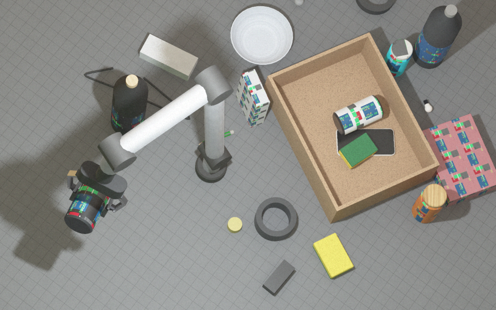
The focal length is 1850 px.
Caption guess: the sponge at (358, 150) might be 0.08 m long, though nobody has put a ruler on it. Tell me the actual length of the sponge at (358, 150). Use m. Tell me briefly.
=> Around 0.09 m, longest side.
